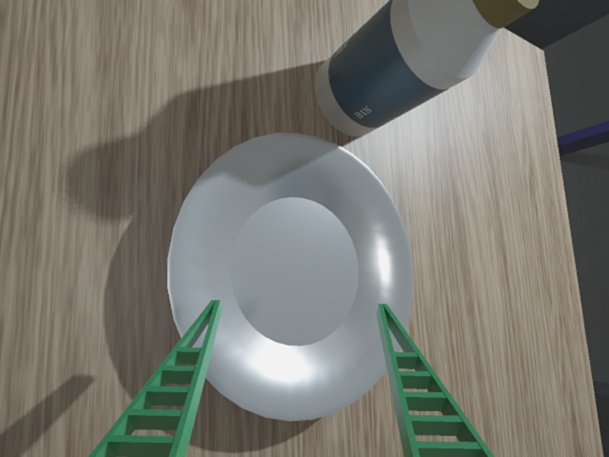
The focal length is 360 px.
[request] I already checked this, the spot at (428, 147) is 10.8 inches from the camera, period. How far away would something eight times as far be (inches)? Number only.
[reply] 86.4
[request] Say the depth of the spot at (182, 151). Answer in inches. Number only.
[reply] 6.9
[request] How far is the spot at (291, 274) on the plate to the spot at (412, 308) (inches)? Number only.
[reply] 3.8
